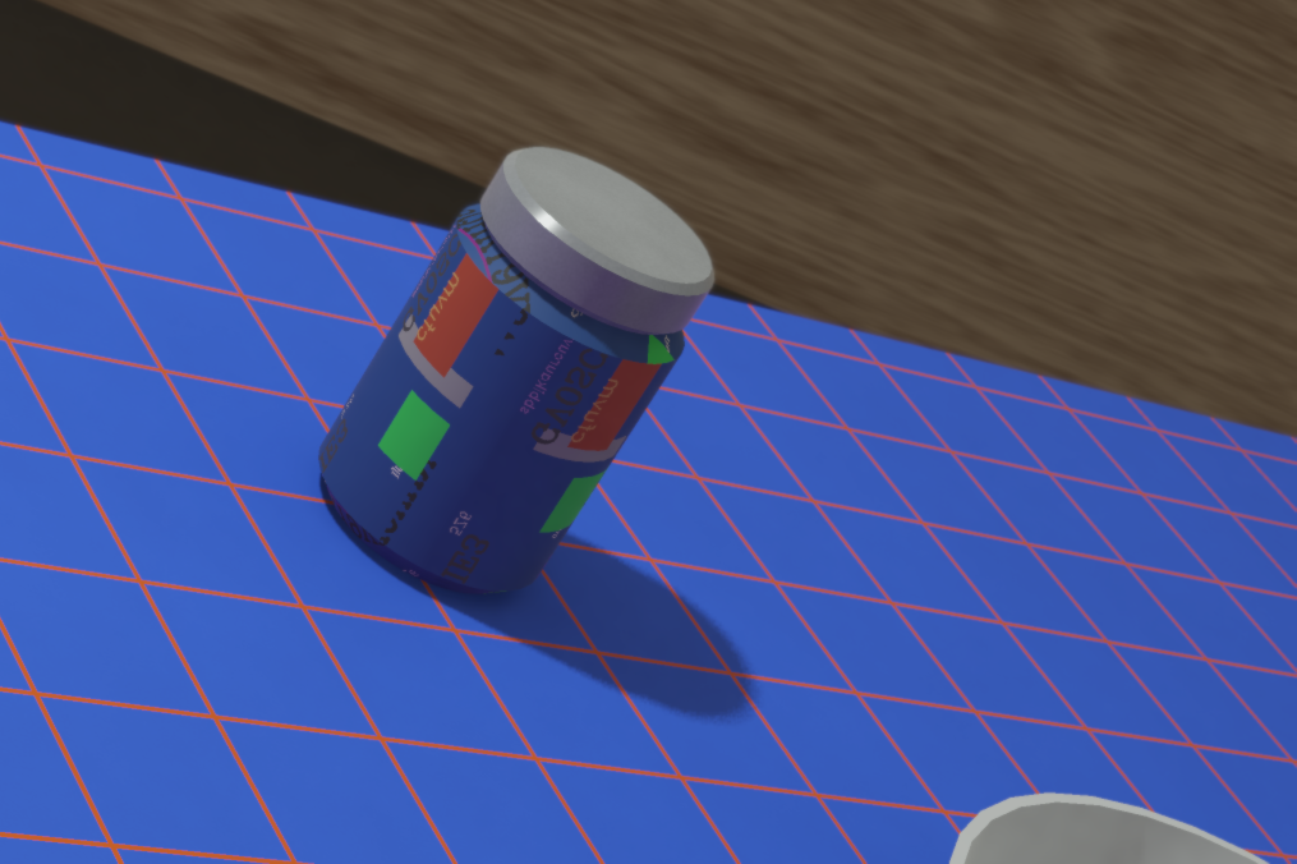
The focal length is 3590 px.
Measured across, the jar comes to 2.4 in.
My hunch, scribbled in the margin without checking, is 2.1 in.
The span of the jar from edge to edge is 2.4 in.
